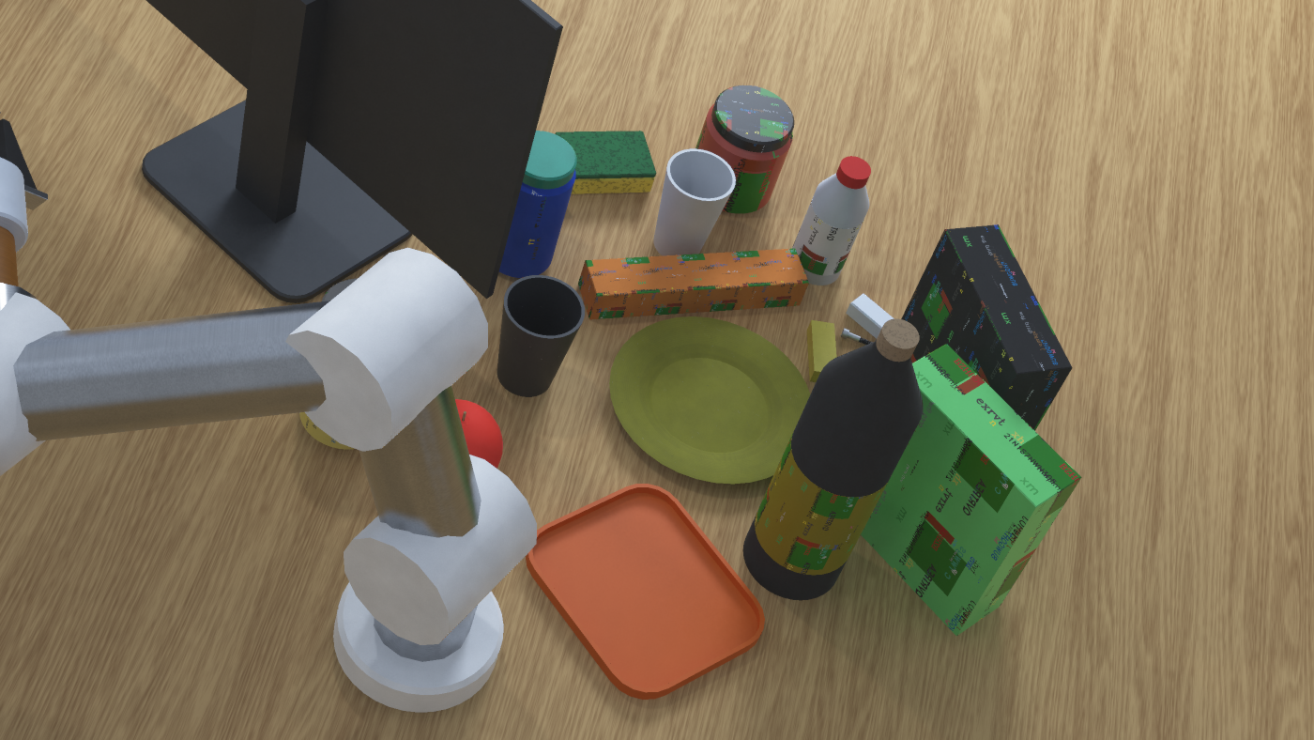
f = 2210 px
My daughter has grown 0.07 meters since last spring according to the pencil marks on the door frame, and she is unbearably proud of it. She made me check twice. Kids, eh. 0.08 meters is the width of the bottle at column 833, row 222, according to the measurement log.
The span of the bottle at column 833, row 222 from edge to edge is 0.08 meters.
